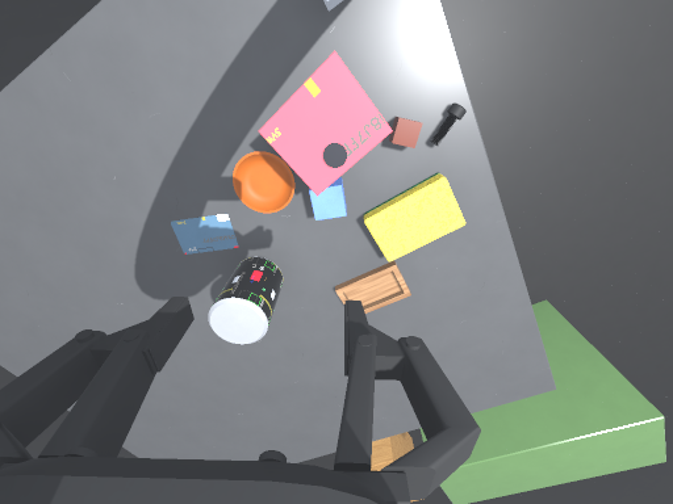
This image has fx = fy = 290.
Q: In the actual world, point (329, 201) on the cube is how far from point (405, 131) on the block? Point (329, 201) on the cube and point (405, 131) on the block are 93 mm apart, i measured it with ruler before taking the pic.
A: 93 mm
